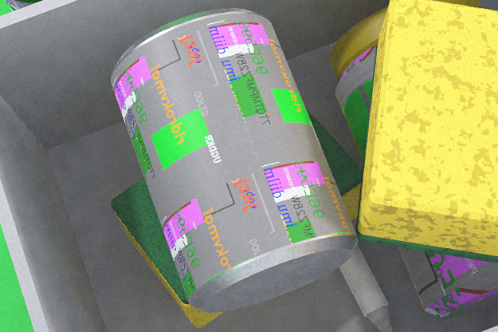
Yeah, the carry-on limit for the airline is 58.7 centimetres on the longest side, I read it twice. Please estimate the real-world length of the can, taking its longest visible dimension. Maybe 12.4 centimetres.
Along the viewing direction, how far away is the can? About 49.3 centimetres from the camera.
